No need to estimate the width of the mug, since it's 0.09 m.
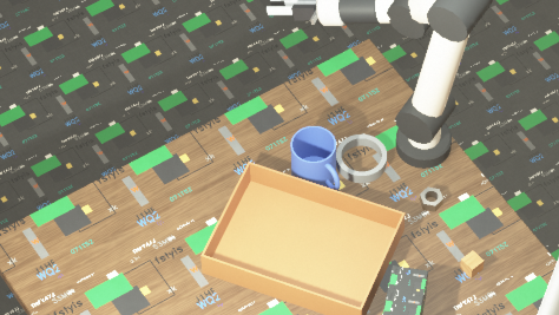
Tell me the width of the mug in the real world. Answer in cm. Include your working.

Actual size = 9.0 cm (as stated)
So the width is 9.0 cm.
